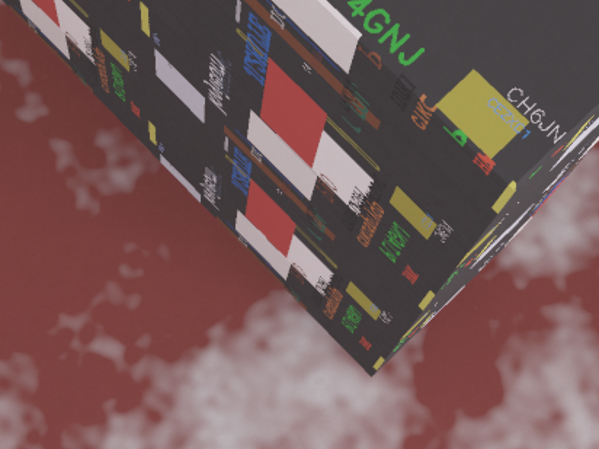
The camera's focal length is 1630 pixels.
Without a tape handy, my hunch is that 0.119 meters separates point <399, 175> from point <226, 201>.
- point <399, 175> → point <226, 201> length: 0.147 meters
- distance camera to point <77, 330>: 0.475 meters
